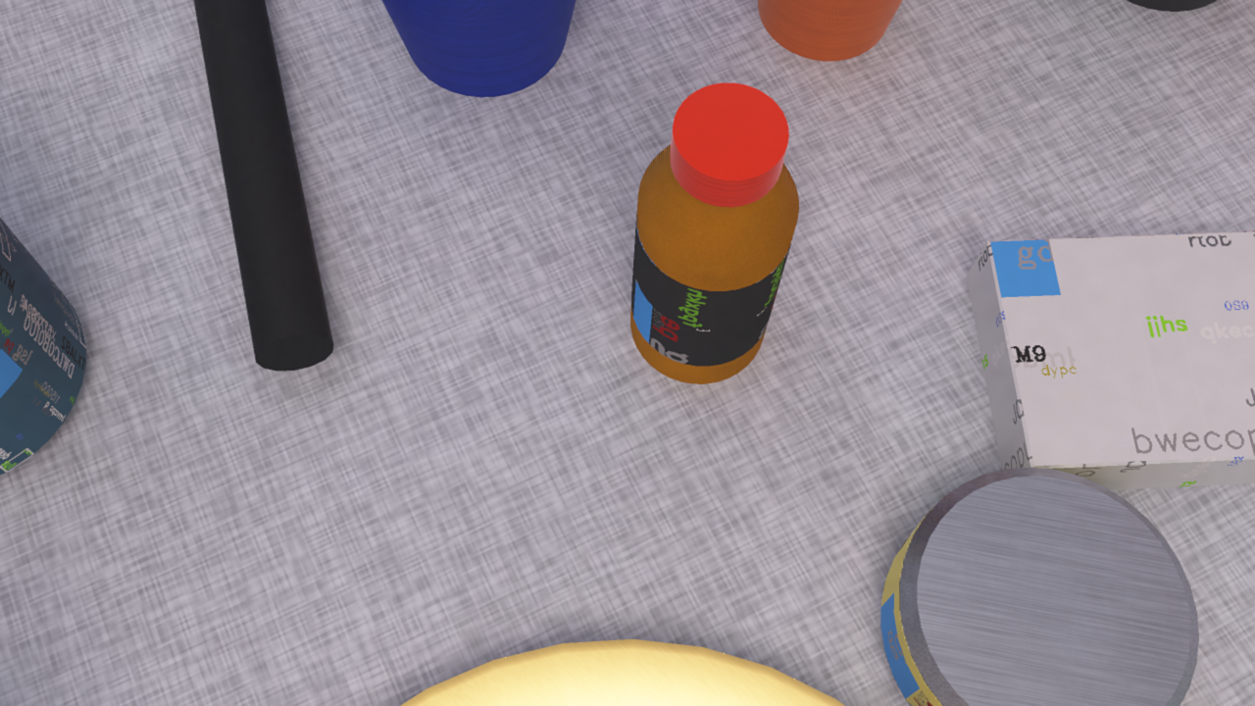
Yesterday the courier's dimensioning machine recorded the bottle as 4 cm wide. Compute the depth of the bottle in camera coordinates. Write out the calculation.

Physical size ≈ 4.0 cm (from the question)
Endpoints: (635, 227), (792, 239)
Size in the image = √((792 - 635)² + (239 - 227)²) = 157 px
Focal length ≈ 1290 px
Depth = focal length × physical size / size in the image = 1290 × 4.0 / 157 = 32.9 cm
